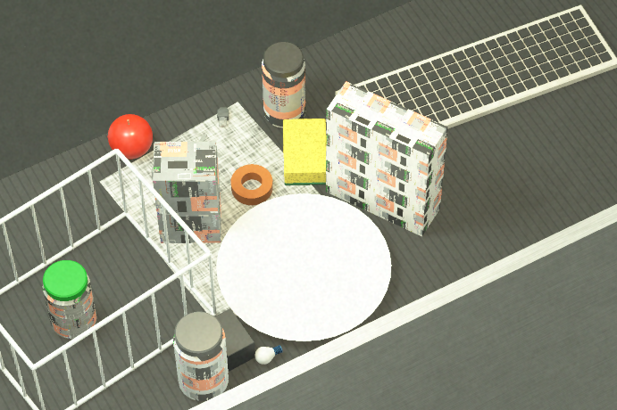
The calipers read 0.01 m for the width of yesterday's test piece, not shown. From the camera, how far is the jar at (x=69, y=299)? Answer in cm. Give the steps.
True span: about 6.5 cm
Endpoints: (47, 304), (92, 293)
Apparent span = sqrt((92 - 47)^2 + (304 - 293)^2) = 46 px
Focal length: about 1920 px
Depth = focal length * true span / apparent span = 1920 * 6.5 / 46 = 271.3 cm
